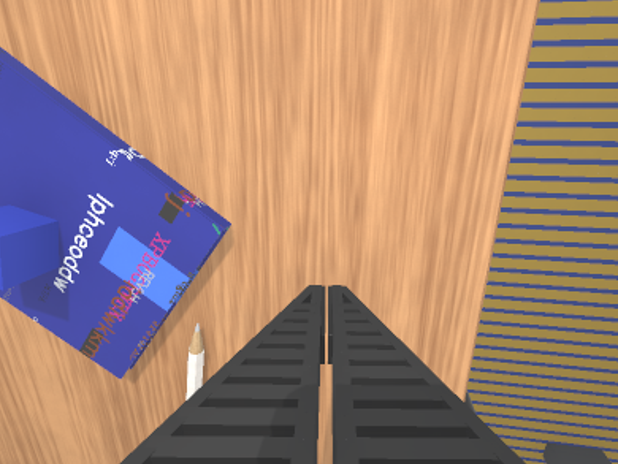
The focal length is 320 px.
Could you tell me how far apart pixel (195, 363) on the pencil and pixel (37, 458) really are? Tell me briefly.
About 21.6 centimetres apart.
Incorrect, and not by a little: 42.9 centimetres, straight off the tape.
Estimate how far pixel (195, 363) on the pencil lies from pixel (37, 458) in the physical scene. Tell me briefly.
I get 42.9 centimetres.
